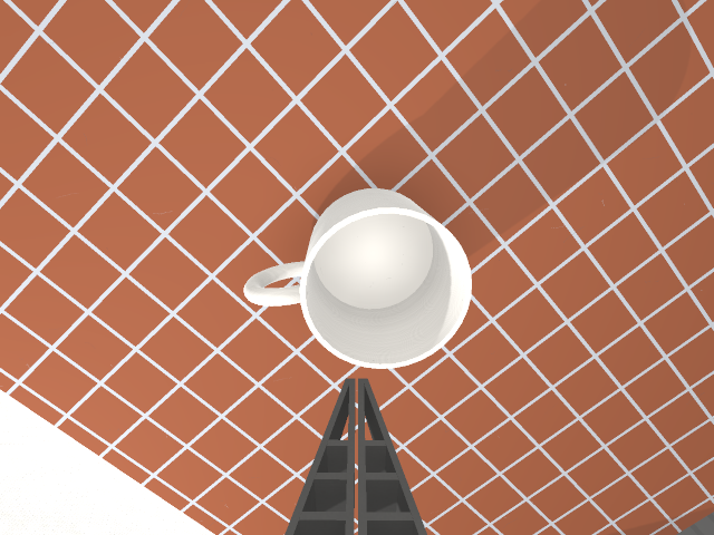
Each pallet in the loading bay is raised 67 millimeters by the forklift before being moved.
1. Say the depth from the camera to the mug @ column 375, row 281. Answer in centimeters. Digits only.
28.6
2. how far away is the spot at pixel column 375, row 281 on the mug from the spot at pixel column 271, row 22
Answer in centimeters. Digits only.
17.6
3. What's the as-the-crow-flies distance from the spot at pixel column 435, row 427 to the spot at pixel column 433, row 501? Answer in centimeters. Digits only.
8.1
